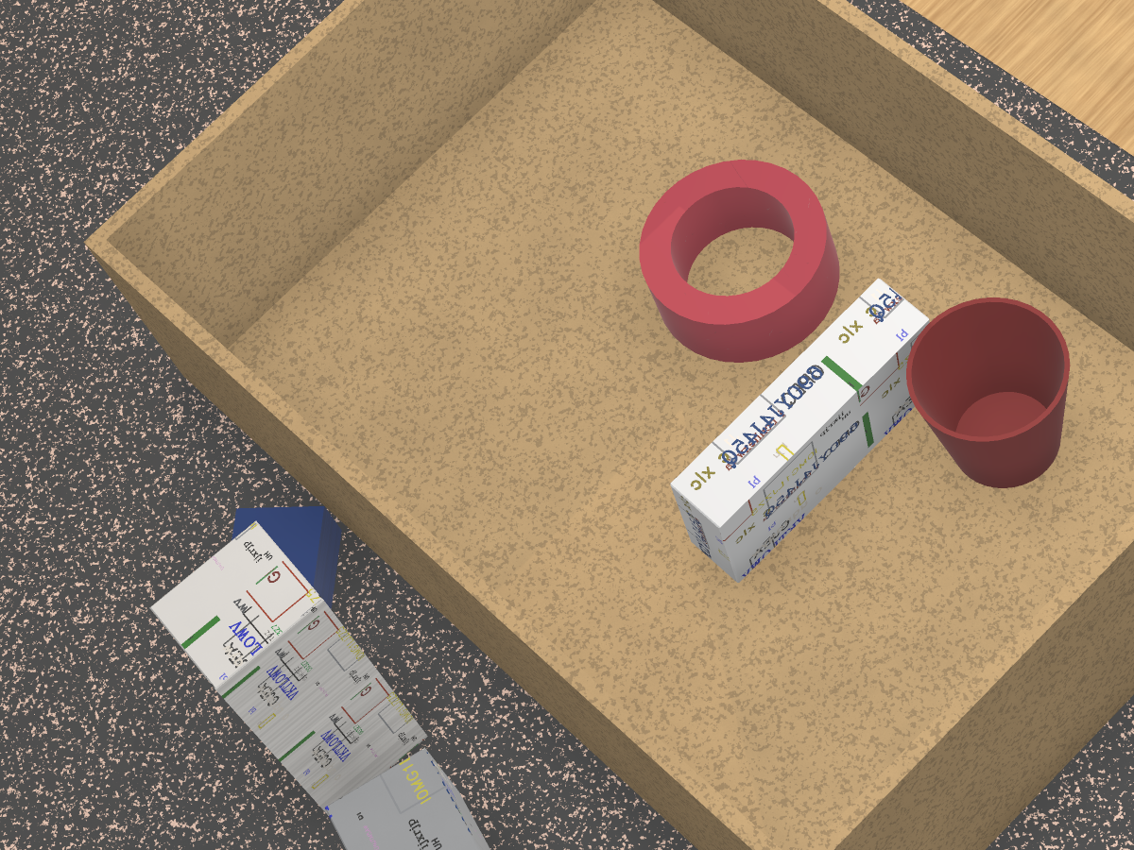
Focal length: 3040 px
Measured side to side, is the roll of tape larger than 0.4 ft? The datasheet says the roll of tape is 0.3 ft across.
No.
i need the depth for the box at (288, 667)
4.3 ft.
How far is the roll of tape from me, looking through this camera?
5 ft.
